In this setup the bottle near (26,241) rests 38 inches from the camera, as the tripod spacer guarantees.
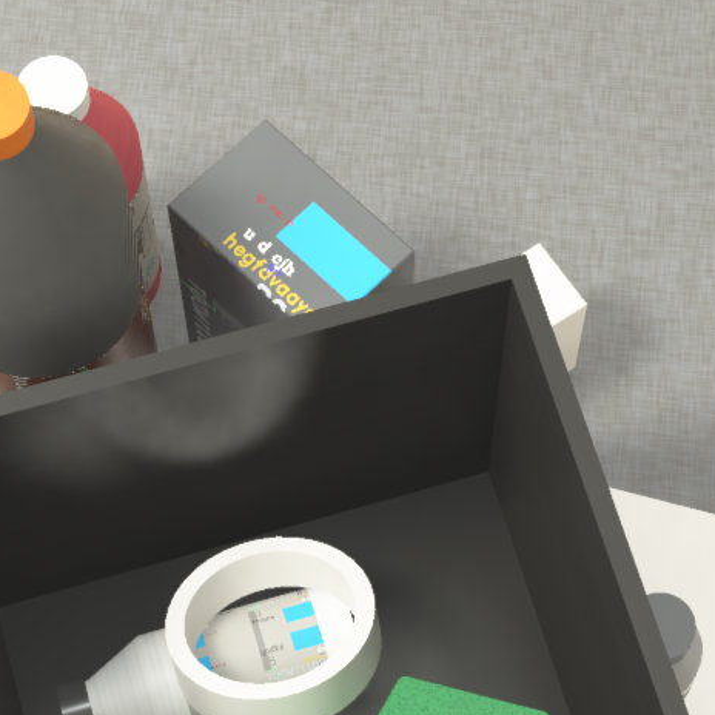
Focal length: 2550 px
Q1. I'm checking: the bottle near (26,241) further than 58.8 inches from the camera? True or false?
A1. false

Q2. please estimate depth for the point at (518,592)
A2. 46 inches

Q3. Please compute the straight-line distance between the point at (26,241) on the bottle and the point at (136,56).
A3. 13.3 inches

